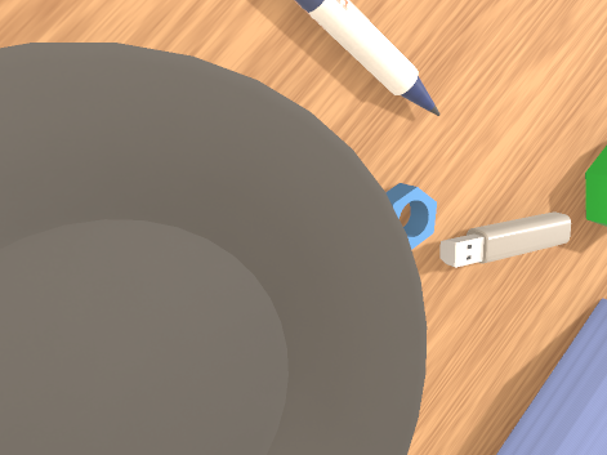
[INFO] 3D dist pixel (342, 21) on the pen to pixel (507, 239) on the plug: 8.9cm.
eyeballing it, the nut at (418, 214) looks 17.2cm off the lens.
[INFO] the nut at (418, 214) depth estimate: 18.6cm.
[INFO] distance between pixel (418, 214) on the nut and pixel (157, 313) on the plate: 8.1cm.
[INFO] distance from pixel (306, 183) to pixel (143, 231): 3.9cm.
